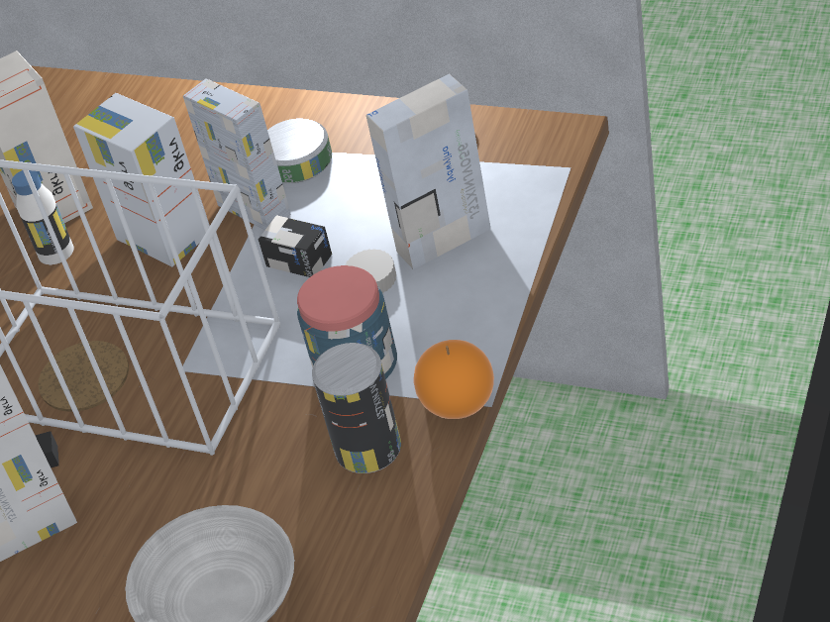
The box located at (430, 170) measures 0.4 feet across.
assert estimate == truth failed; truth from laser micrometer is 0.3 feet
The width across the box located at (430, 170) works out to 0.3 feet.
